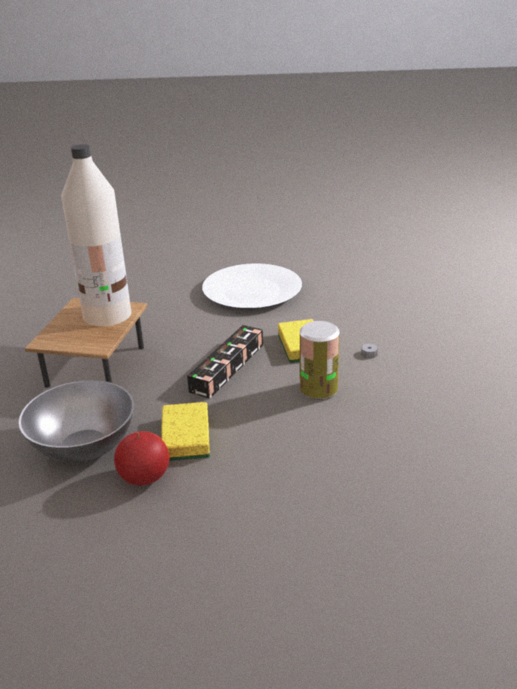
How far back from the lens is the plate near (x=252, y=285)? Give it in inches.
63.4
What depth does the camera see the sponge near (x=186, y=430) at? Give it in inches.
44.3
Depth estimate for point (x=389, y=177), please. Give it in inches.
88.2
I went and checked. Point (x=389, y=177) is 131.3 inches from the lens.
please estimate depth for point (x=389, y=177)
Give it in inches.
131.3
